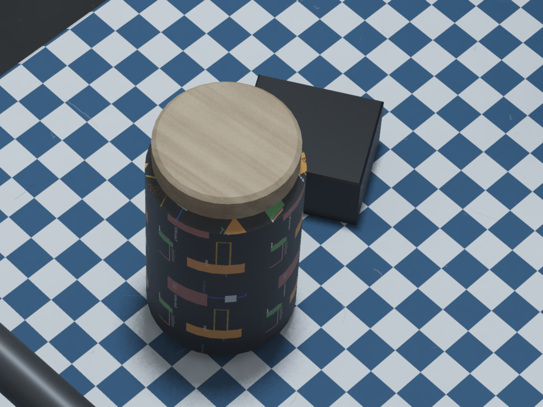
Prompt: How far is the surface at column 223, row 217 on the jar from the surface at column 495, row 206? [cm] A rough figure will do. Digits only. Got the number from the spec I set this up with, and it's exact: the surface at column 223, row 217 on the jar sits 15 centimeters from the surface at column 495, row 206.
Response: 15

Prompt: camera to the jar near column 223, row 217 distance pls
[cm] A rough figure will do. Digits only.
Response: 79

